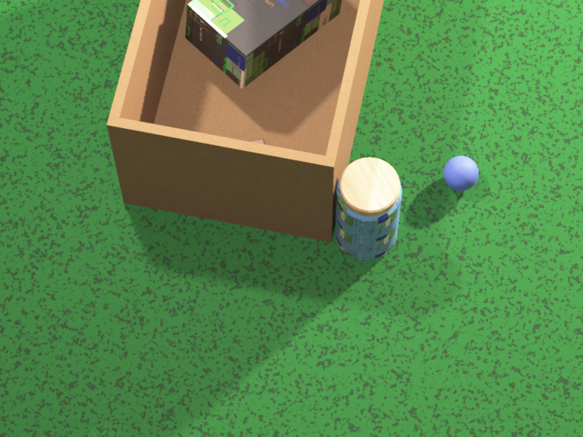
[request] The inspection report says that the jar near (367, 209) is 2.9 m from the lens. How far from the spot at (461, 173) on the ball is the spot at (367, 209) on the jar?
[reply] It comes to 0.24 m.
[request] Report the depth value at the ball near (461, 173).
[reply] It's 3.07 m away.
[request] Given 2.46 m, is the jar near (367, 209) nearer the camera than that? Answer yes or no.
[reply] No
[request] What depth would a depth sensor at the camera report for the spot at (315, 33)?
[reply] The depth is 3.23 m.
